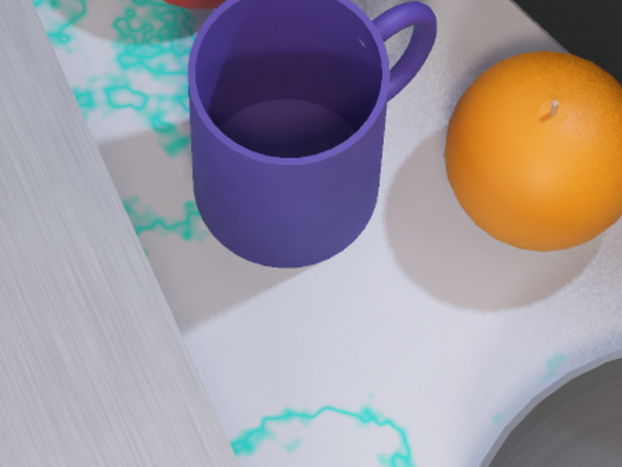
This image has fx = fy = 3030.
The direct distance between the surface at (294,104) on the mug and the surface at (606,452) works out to 0.21 metres.
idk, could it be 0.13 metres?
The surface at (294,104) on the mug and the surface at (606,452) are 0.21 metres apart.
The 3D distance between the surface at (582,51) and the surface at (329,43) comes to 0.42 metres.
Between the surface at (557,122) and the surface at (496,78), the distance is 0.04 metres.
